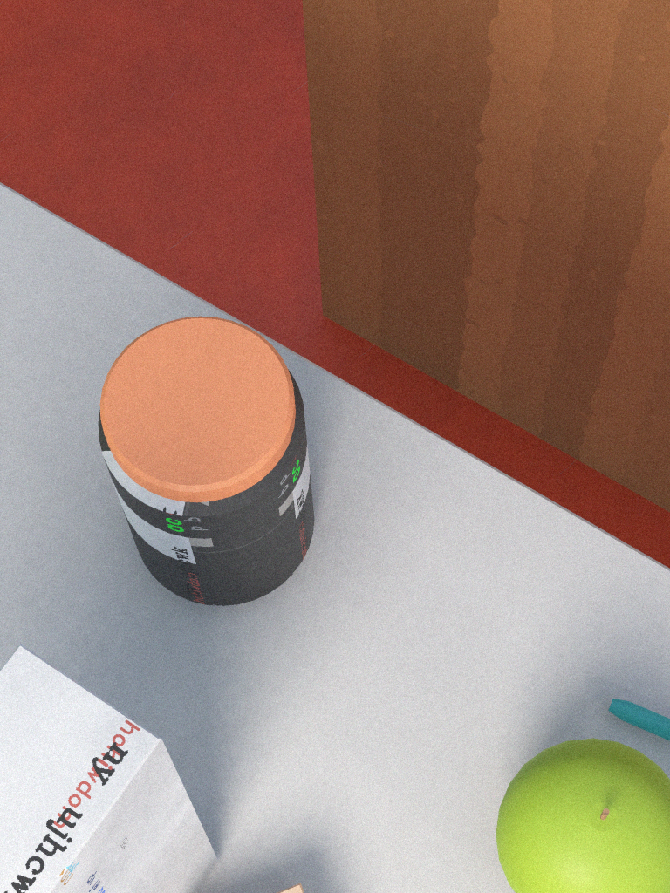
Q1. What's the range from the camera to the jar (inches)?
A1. 27.2

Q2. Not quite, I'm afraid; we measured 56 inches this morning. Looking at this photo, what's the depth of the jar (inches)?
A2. 56

